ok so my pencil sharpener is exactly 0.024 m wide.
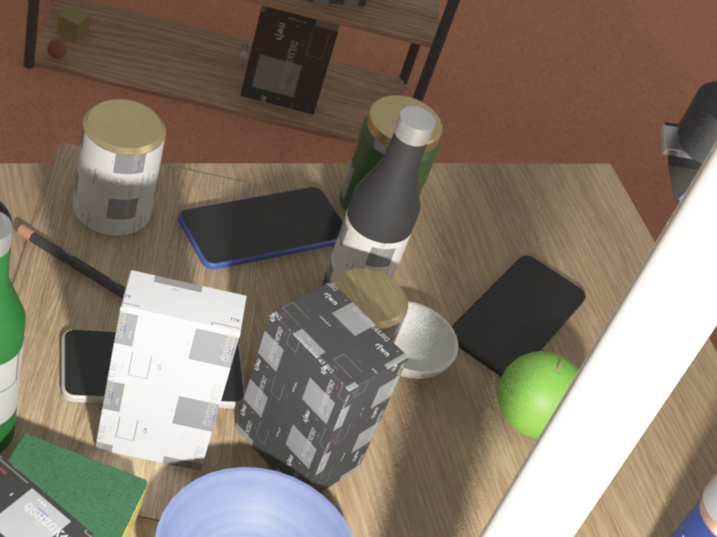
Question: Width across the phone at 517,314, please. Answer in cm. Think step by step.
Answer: Distance from the camera ≈ 124.2 cm
Edge pixels: (489, 288), (546, 344)
Span in the image = sqrt((546 - 489)^2 + (344 - 288)^2) = 80 px
Focal length ≈ 1280 px
True span = distance from the camera * span in the image / focal length = 124.2 * 80 / 1280 = 7.8 cm
